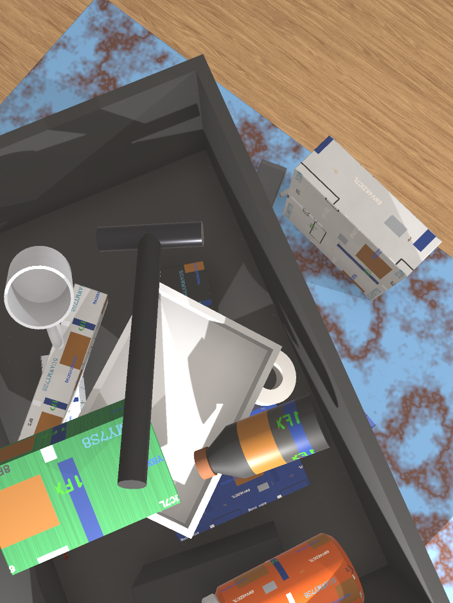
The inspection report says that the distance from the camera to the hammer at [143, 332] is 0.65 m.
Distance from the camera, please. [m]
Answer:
0.65m
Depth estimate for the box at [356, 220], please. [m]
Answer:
0.717m
